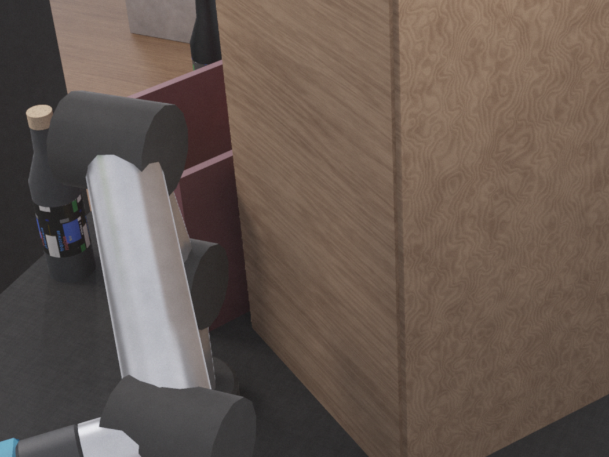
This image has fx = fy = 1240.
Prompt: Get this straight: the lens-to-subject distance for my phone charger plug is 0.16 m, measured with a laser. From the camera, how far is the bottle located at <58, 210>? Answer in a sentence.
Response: The depth is 1.5 m.

